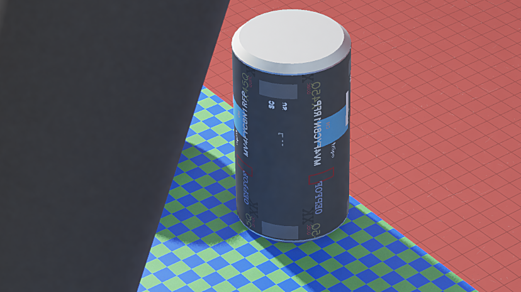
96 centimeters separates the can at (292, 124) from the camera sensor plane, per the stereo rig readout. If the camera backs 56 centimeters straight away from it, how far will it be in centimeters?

152

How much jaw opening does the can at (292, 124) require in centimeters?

6.5

